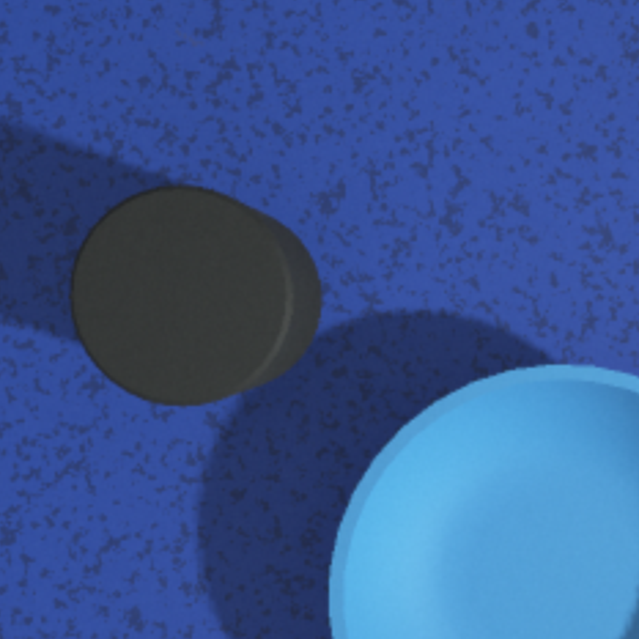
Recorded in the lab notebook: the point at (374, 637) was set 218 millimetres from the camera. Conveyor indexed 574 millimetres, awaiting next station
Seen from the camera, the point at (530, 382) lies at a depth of 208 millimetres.
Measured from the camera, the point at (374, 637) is 218 millimetres away.
